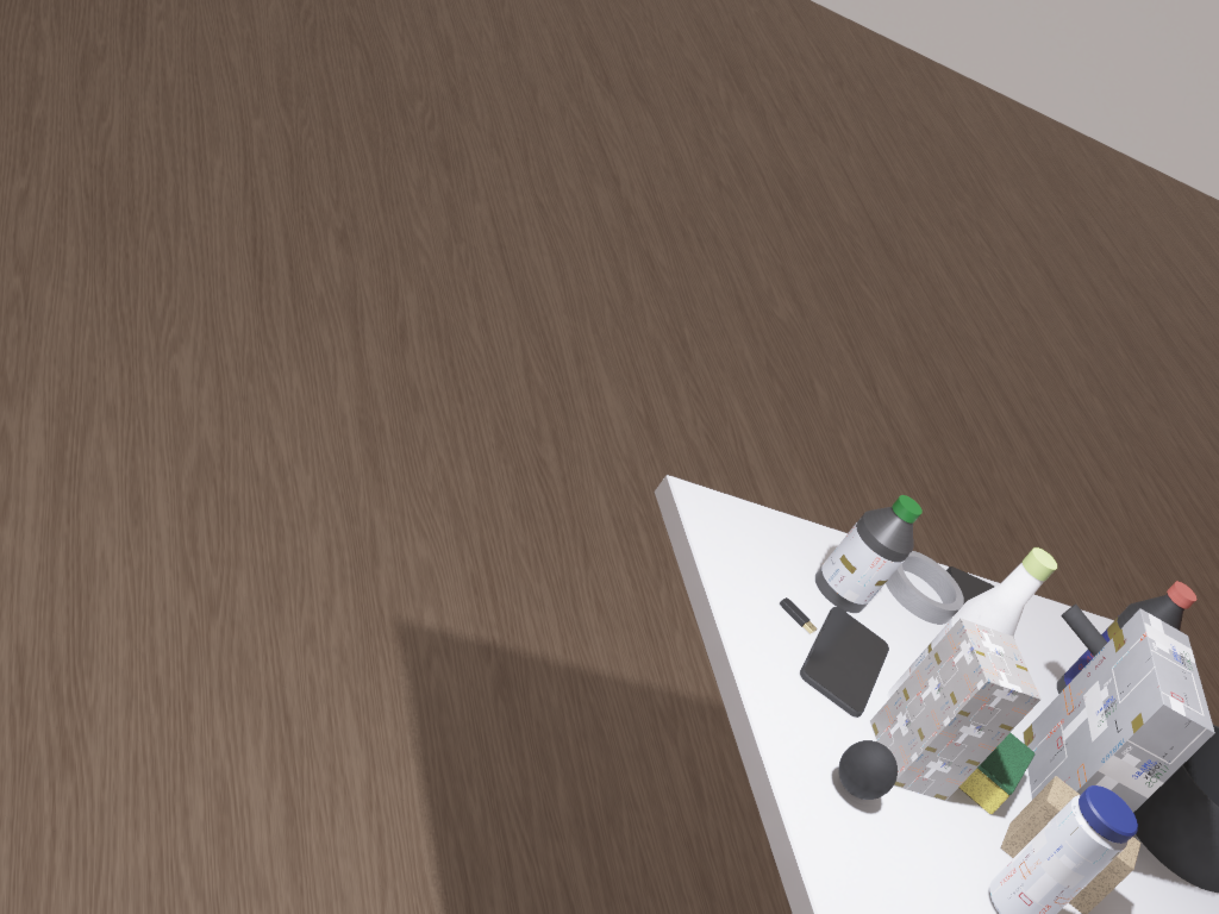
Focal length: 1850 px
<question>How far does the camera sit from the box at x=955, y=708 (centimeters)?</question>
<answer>Roughly 178 cm from the viewpoint.</answer>
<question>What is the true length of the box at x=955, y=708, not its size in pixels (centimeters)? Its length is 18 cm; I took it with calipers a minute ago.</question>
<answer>The stated value is 18 cm.</answer>
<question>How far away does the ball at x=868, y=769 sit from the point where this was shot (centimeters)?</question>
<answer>That's 180 cm.</answer>
